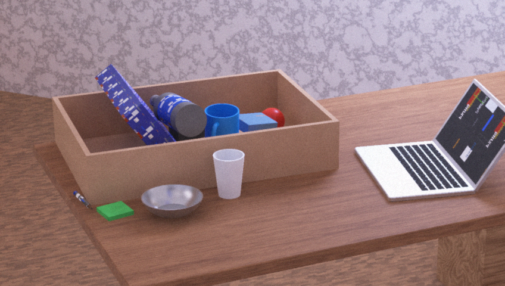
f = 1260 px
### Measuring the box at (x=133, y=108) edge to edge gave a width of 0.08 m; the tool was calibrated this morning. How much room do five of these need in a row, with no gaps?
0.4 m

